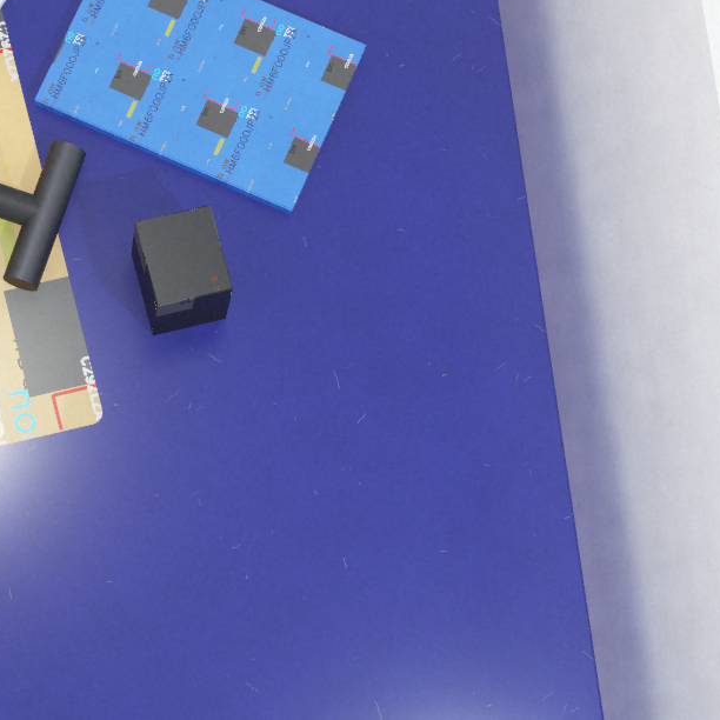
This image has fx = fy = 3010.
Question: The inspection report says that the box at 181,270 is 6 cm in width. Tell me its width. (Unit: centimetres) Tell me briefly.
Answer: 6 cm

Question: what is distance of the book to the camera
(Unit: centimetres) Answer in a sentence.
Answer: The depth is 216 cm.

